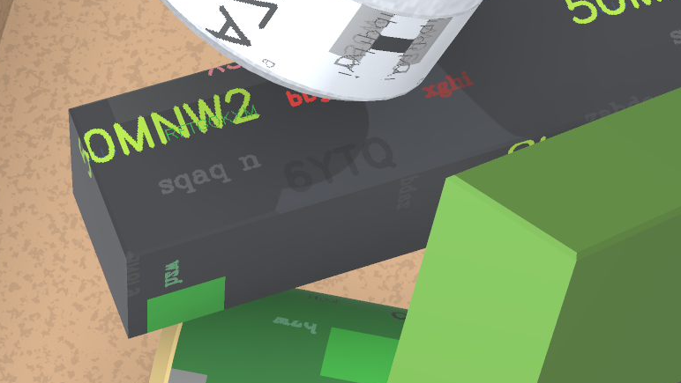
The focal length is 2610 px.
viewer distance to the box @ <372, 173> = 606 mm.
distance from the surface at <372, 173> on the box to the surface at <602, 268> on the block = 99 mm.
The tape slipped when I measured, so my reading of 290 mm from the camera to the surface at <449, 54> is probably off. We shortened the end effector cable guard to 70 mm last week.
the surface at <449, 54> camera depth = 625 mm.
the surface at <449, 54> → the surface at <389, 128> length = 26 mm.
